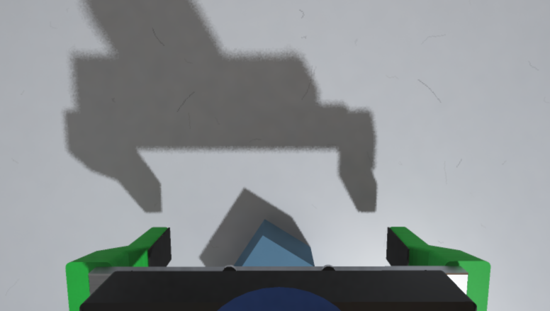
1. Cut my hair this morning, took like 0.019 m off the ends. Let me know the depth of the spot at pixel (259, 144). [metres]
Approx. 0.178 m
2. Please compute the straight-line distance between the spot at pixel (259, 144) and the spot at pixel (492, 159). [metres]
Approx. 0.126 m
